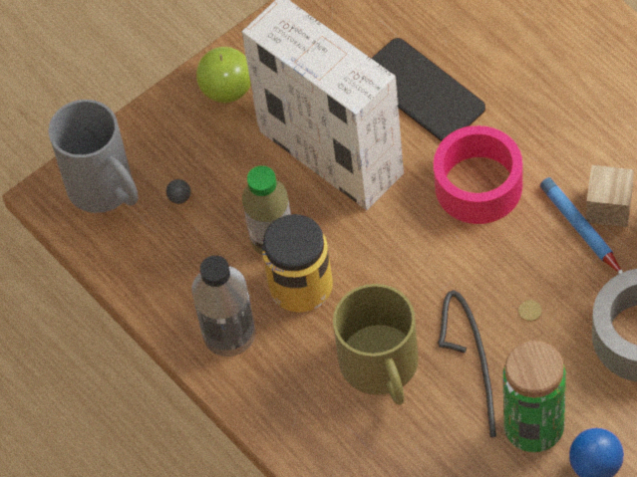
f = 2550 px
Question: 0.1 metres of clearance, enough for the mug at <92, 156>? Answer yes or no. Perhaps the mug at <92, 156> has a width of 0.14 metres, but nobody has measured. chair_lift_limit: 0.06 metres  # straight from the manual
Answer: Yes.

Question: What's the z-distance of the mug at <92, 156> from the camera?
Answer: About 2.71 metres.

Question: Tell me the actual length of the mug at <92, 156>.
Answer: About 0.13 metres.

